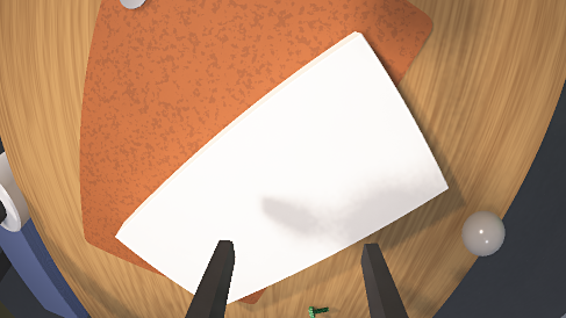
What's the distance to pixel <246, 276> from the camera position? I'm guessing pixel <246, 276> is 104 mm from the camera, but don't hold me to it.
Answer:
238 mm.
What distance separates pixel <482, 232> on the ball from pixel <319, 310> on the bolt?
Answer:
194 mm.
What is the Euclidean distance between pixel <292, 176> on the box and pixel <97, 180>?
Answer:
179 mm.
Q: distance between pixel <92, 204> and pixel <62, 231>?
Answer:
88 mm.
